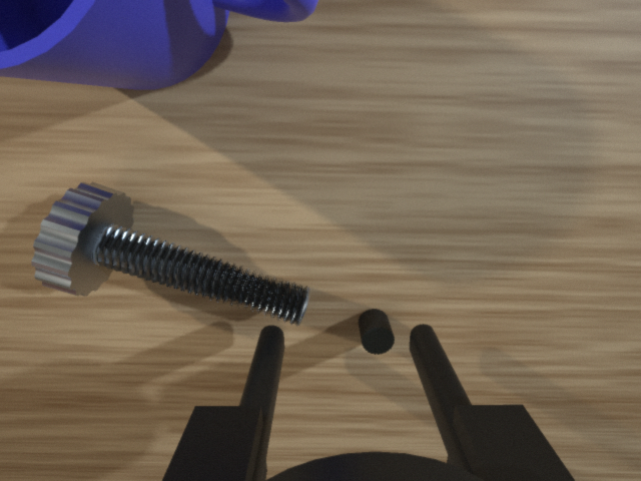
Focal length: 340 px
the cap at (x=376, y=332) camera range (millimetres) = 177
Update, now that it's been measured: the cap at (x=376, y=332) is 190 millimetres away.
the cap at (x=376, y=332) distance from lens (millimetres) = 190
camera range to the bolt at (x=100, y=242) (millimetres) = 154
